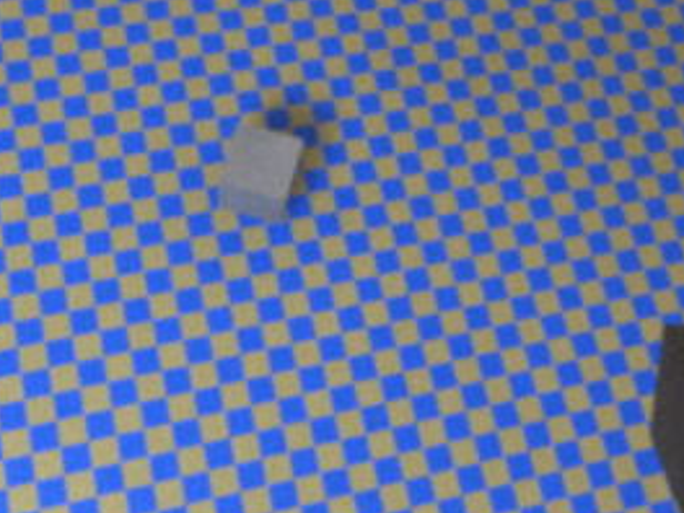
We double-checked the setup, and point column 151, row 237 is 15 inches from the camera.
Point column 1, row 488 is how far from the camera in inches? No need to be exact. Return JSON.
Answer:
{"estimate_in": 14}
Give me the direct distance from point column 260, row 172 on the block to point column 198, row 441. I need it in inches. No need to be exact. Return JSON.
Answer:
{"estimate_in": 4}
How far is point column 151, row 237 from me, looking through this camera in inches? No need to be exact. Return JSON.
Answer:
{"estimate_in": 15}
